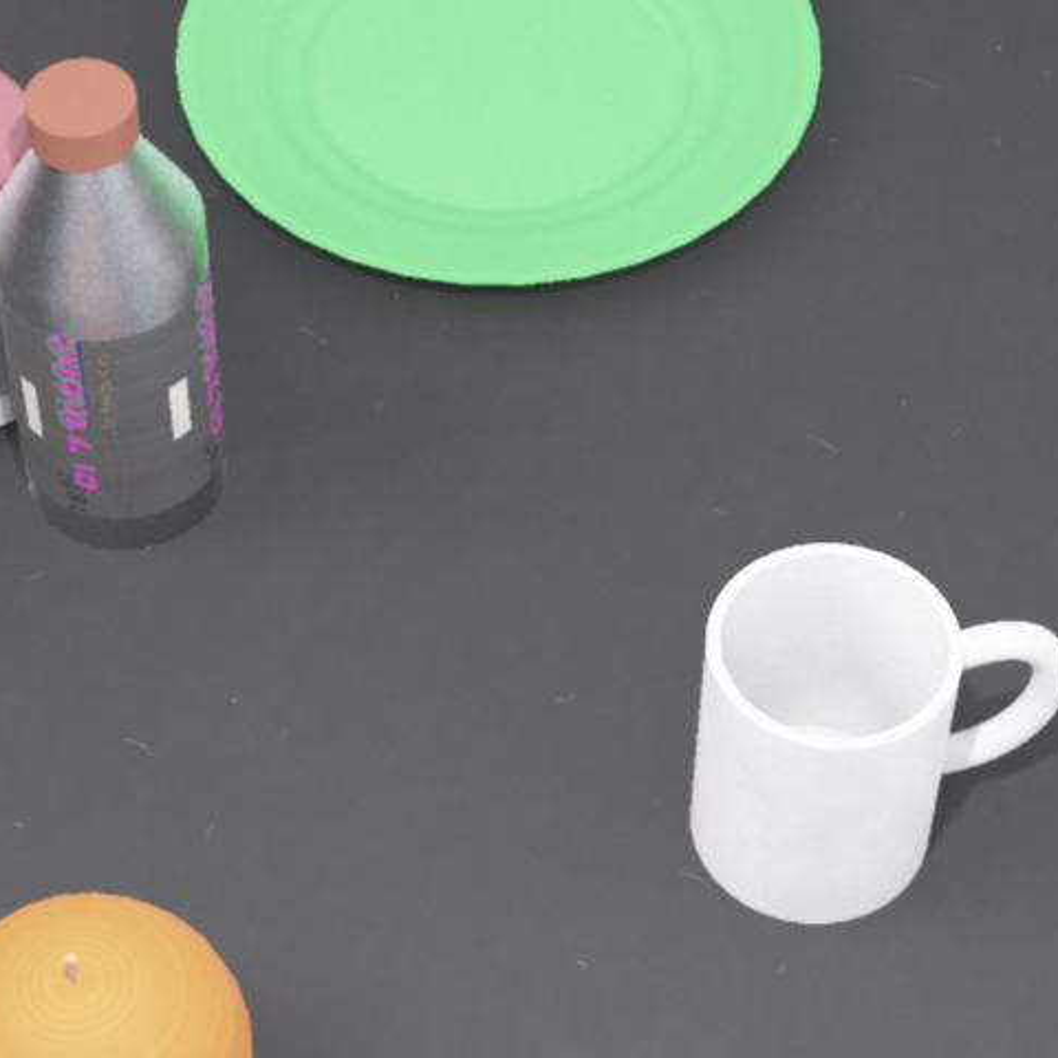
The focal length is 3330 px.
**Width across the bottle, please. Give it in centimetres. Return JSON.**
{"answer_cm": 5.8}

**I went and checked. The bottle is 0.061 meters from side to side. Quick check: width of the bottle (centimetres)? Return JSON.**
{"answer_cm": 6.1}

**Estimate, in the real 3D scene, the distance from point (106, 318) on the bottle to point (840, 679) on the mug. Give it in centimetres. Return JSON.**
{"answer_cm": 23.7}

